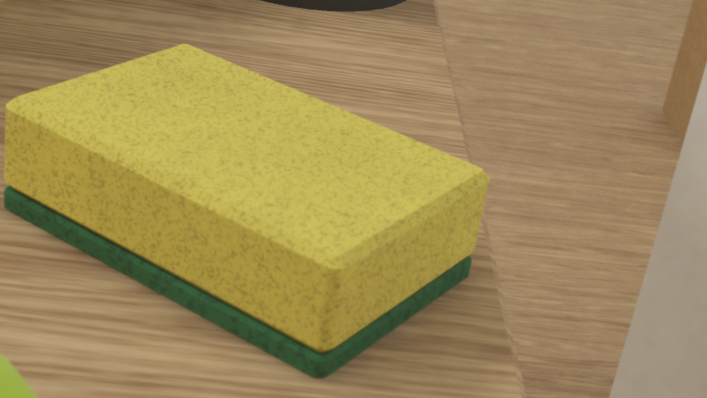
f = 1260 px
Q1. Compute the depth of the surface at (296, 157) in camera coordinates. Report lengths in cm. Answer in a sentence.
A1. The distance between the lens and the surface at (296, 157) is 28.4 centimetres.

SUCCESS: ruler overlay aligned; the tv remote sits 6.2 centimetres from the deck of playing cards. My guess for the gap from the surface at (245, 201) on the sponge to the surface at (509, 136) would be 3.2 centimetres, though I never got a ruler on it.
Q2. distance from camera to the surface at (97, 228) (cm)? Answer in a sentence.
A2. The distance between the lens and the surface at (97, 228) is 28.4 centimetres.

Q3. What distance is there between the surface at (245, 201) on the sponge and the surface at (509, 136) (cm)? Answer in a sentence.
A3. The direct distance between the surface at (245, 201) on the sponge and the surface at (509, 136) works out to 198.6 centimetres.

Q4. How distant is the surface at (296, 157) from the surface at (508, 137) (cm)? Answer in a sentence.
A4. Taking depth into account, the surface at (508, 137) and the surface at (296, 157) are 195.5 centimetres apart.

